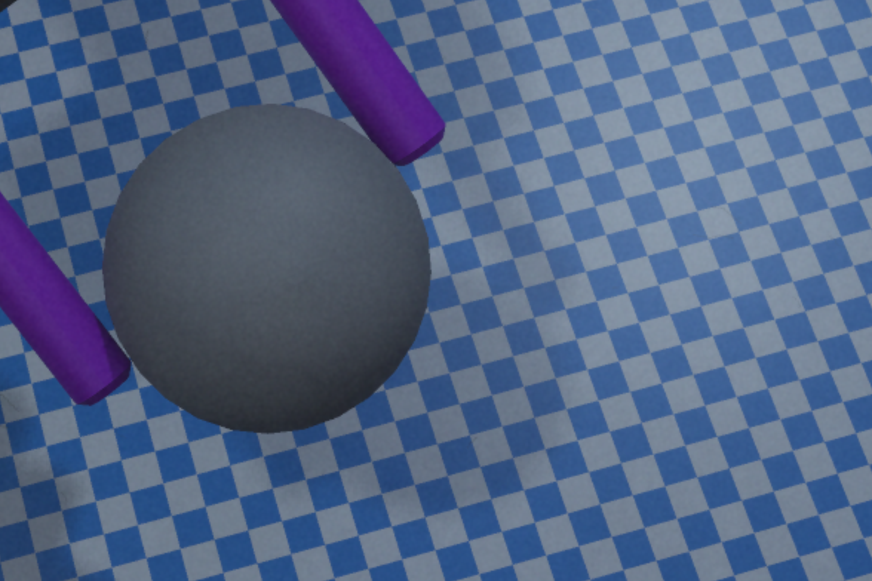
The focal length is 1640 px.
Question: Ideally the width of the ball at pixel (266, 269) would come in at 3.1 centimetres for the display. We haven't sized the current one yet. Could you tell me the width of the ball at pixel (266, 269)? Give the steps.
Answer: Distance from the camera: about 27.3 cm
Edges: (151, 152), (381, 383)
Span in pixels = sqrt((381 - 151)^2 + (383 - 152)^2) = 326 px
Physical span = distance from the camera * span in pixels / focal length = 27.3 * 326 / 1640 = 5.4 cm
